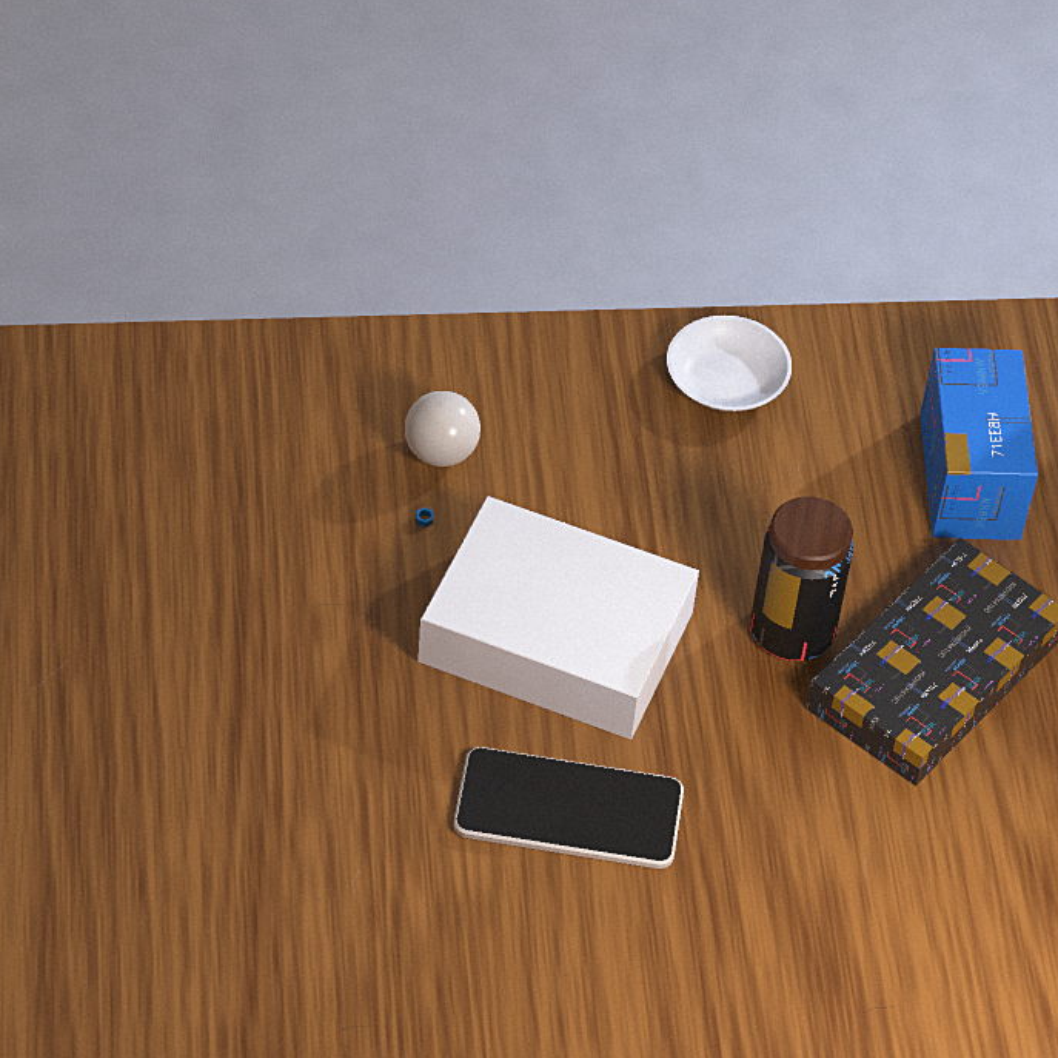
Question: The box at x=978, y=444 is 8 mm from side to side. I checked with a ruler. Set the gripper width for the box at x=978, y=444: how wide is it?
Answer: I think there's been a mix-up: it looks like 8 cm, not 8 mm.

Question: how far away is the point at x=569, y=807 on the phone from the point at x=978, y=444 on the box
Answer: 42 cm.

